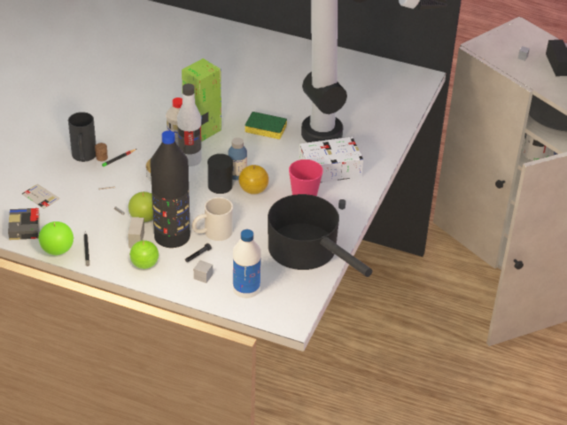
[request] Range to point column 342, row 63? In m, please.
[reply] about 3.56 meters
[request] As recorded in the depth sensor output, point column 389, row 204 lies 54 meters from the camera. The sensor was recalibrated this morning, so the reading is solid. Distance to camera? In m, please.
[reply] About 3.93 meters, going by the photo. Is 54 meters a typo?
